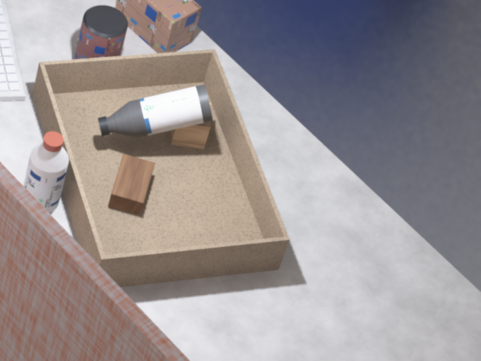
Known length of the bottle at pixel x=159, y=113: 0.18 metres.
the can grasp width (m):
0.07
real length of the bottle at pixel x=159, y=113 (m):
0.18
